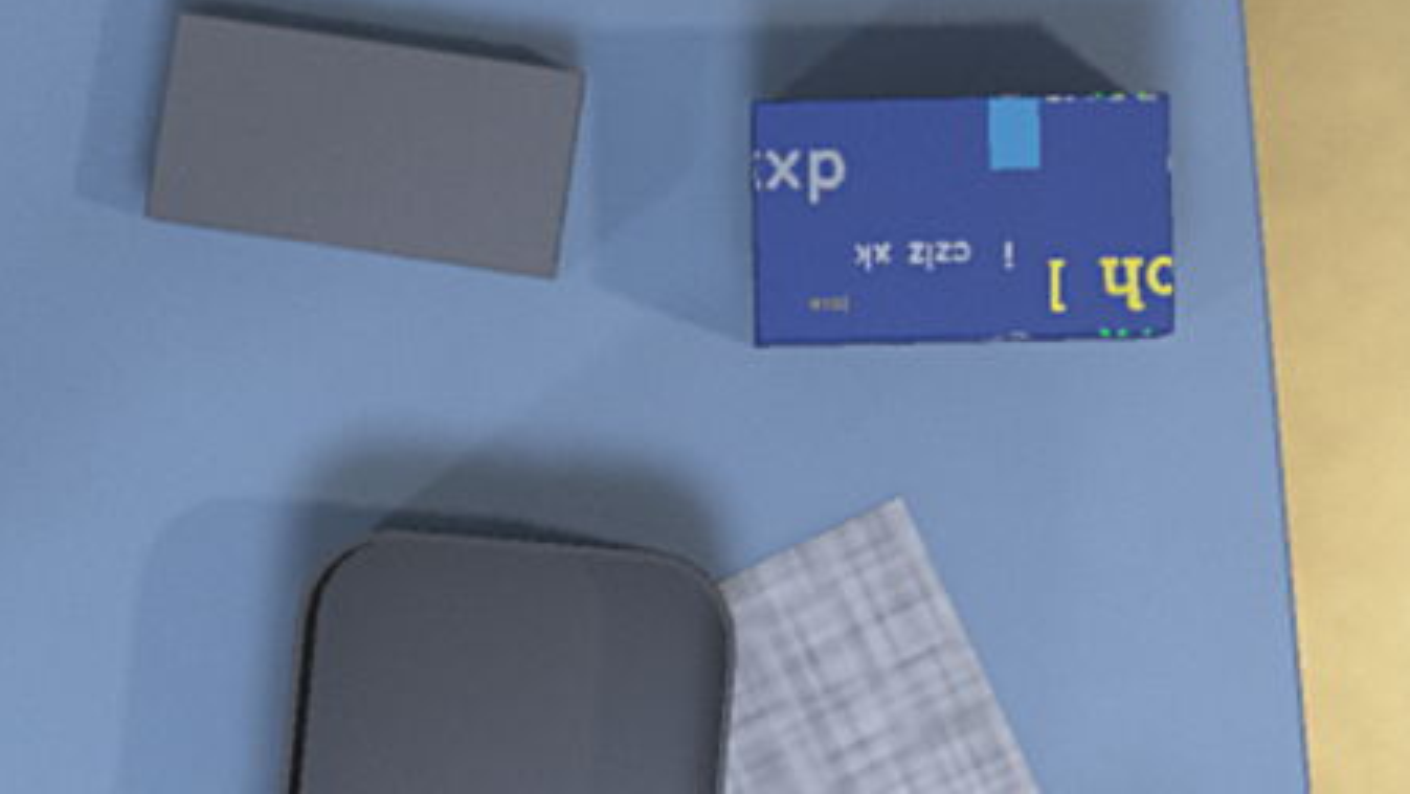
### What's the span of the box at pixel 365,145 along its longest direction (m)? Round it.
0.1 meters

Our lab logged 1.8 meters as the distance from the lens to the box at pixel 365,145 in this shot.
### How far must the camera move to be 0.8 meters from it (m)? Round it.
1 meter

